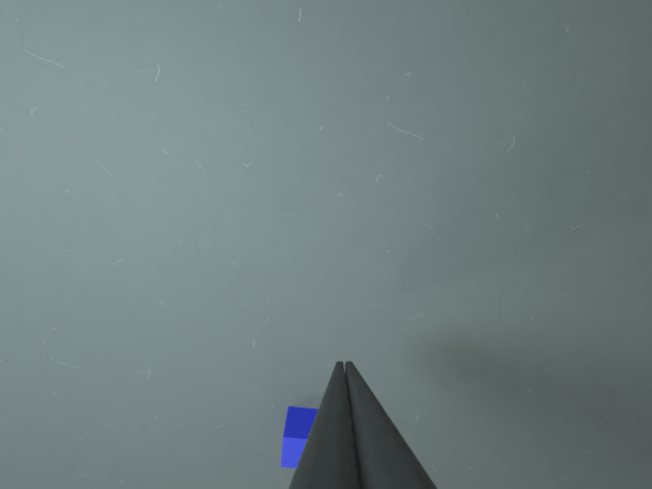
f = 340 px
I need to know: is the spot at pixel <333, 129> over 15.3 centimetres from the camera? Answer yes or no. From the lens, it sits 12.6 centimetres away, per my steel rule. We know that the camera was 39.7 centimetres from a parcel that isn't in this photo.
No
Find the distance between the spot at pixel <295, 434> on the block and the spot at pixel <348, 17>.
I get 16.9 centimetres.
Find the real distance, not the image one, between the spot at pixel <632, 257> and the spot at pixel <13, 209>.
I get 25.6 centimetres.
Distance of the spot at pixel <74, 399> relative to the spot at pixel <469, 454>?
Straight line: 20.3 centimetres.
